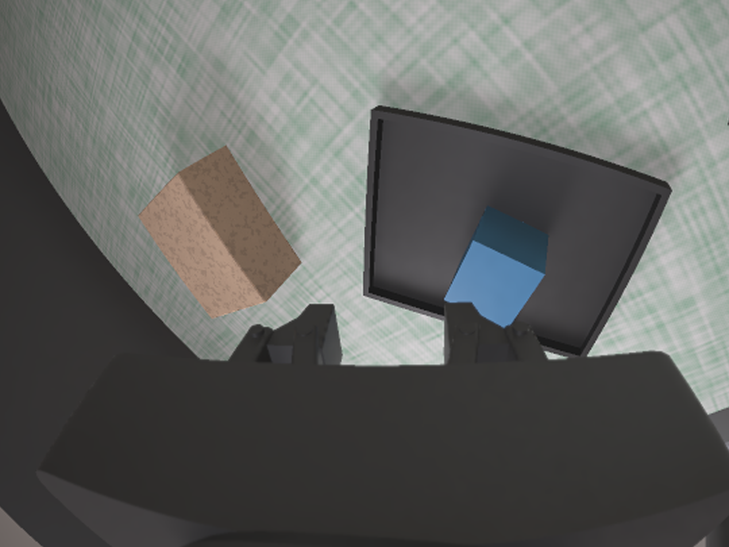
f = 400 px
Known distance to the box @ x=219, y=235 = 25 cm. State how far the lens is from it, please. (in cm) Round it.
25 cm.
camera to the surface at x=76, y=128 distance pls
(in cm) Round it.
The camera is 35 cm from the surface at x=76, y=128.
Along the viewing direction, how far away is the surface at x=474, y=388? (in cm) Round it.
6 cm.
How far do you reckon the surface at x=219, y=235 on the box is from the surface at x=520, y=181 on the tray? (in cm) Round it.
I get 19 cm.
